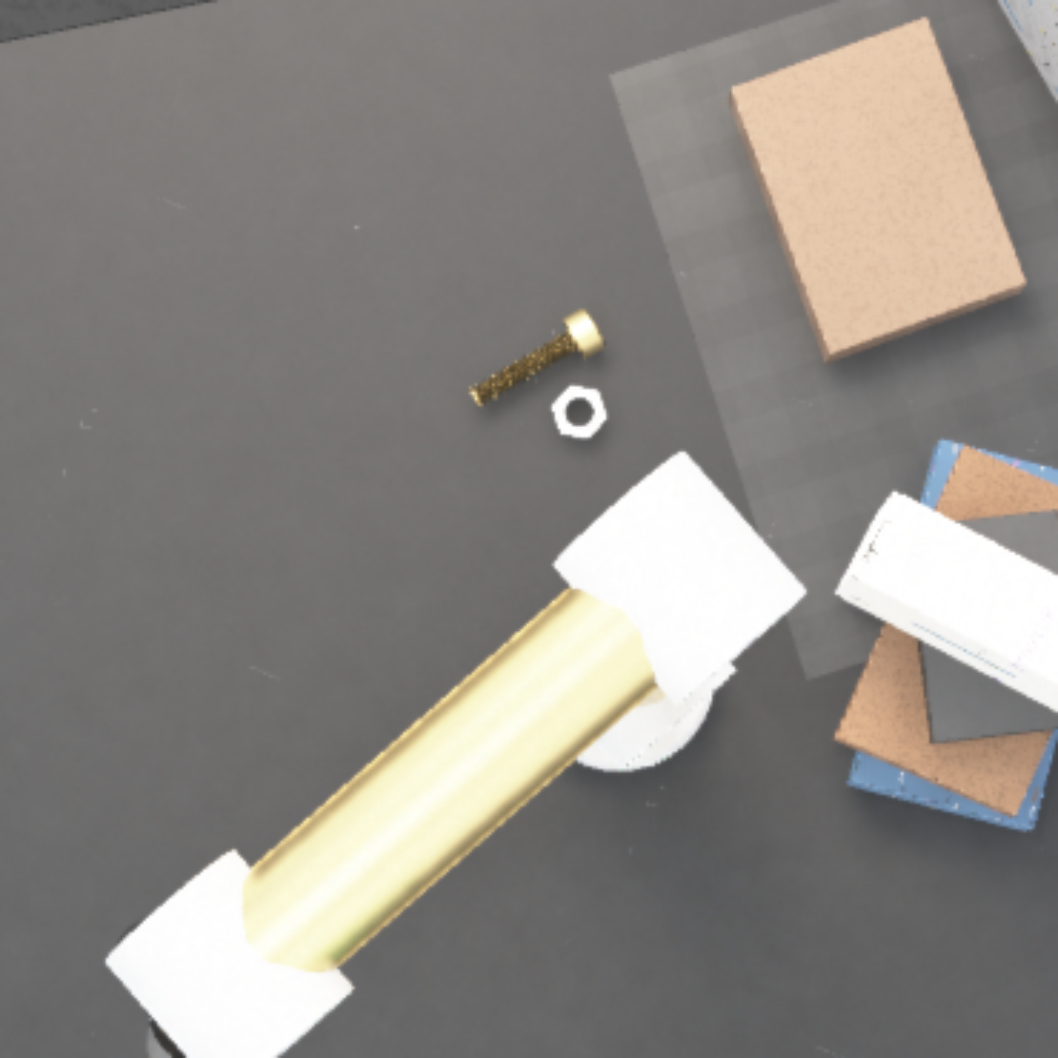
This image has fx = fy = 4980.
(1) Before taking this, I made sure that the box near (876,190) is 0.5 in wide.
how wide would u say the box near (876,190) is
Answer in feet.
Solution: That 0.5 in doesn't fit this picture. I'd estimate 0.5 feet.
